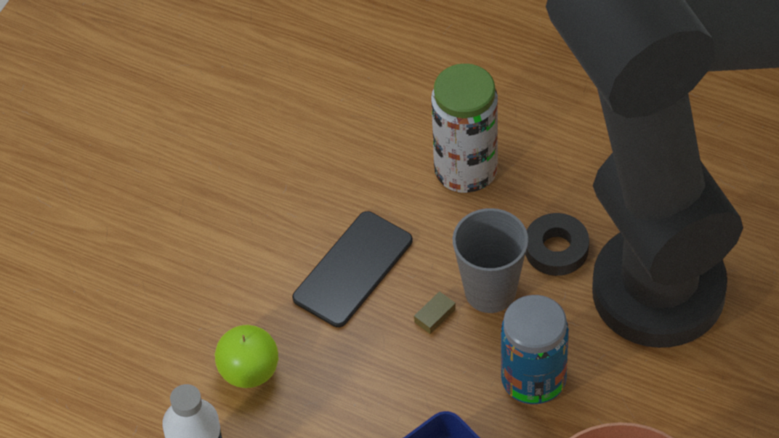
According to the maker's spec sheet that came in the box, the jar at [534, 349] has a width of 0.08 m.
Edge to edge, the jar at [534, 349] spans 0.08 m.
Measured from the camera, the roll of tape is 3.1 m away.
